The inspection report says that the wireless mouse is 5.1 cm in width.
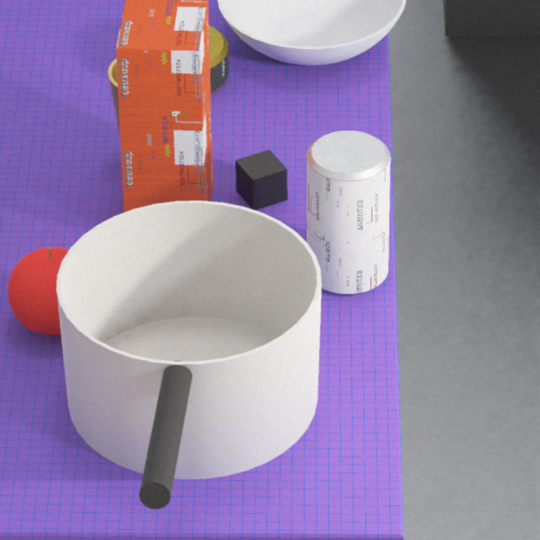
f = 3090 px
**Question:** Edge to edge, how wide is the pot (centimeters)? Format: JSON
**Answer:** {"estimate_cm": 19}

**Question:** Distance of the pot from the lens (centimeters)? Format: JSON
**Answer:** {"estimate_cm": 248}

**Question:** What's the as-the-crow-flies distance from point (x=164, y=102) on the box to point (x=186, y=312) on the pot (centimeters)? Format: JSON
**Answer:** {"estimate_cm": 17}

